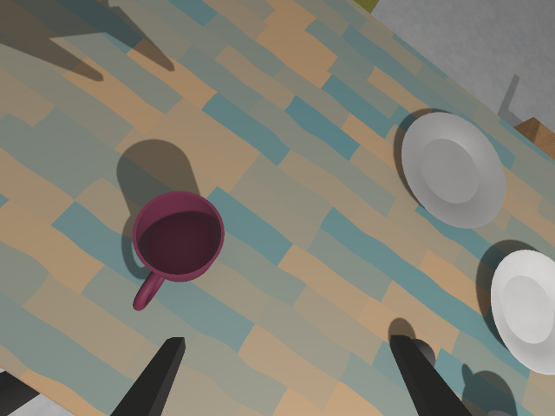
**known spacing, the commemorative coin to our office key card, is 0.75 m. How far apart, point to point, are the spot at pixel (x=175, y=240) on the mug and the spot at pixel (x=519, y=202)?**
0.553 m.

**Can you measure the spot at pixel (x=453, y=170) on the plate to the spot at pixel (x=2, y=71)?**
0.627 m.

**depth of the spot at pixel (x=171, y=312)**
0.352 m.

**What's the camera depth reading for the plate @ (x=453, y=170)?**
0.508 m.

